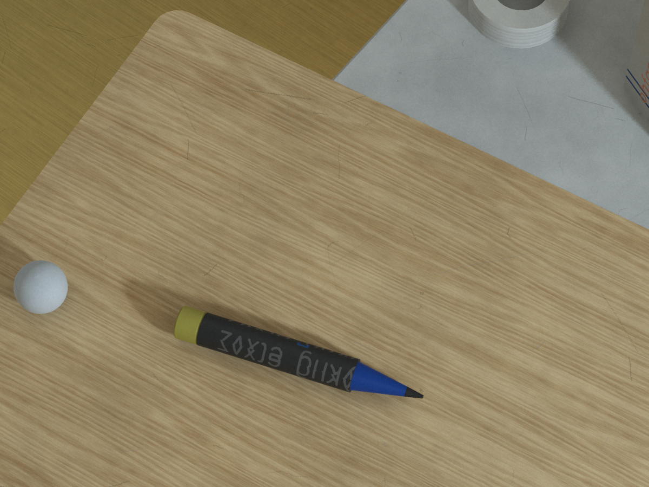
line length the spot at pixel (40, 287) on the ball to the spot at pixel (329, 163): 7 in.
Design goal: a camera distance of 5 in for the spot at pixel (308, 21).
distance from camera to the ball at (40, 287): 35 in.
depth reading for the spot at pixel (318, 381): 35 in.
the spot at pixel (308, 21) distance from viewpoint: 82 in.
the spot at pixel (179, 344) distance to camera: 35 in.
